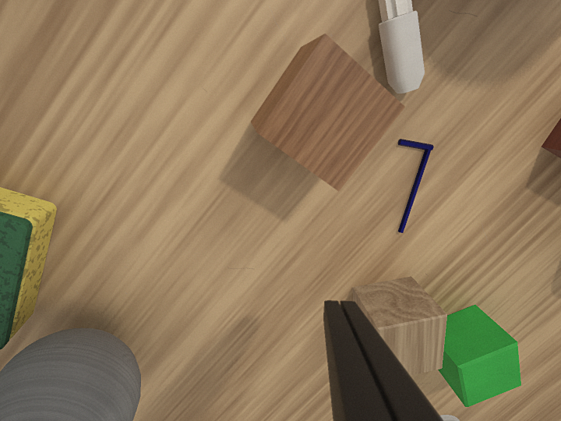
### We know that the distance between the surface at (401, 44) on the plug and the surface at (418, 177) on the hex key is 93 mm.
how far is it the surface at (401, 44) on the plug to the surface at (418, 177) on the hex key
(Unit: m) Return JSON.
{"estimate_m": 0.093}

